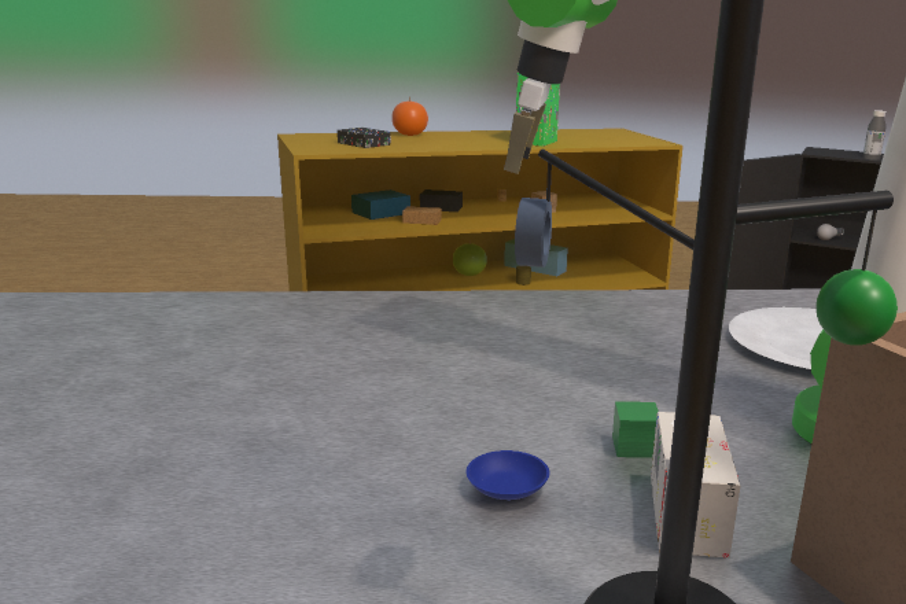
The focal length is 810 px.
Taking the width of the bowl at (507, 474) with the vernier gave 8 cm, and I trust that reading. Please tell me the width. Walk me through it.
Real size = 8.0 cm (from the question)
No estimate is needed, so the answer is 8.0 cm.
